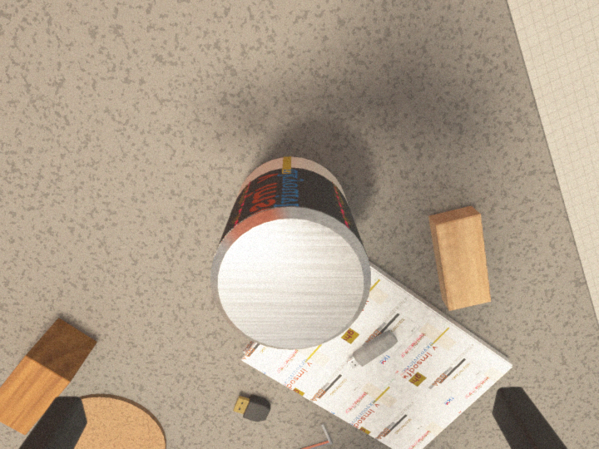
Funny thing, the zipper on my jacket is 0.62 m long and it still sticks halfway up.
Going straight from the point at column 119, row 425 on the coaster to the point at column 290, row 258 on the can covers 0.27 m.
